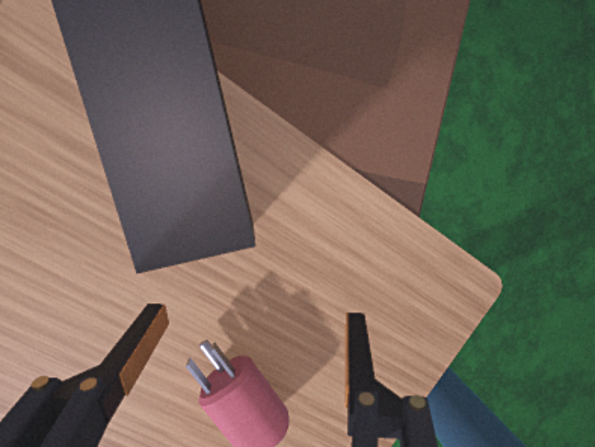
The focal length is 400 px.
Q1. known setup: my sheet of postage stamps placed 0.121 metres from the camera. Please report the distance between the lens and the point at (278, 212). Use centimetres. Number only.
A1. 18.9

